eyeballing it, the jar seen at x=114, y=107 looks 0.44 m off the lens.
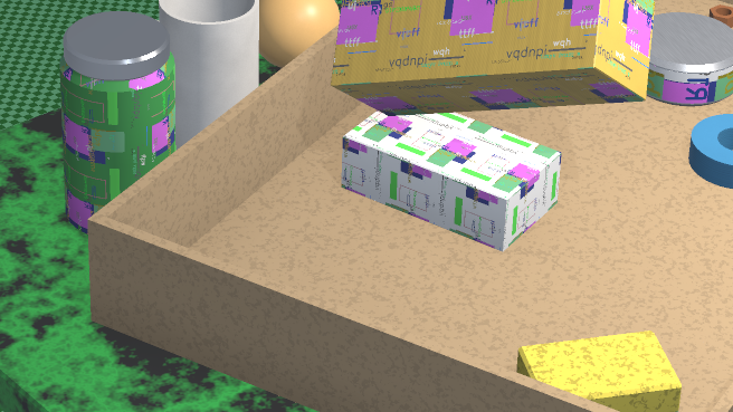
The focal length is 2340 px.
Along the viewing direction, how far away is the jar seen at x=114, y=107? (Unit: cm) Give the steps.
Real size ≈ 7.0 cm
Endpoints: (61, 124), (174, 119)
Size in the image = √((174 − 61)² + (124 − 119)²) = 113 px
Depth = focal length × real size ÷ size in the image = 2340 × 7.0 ÷ 113 = 145.0 cm
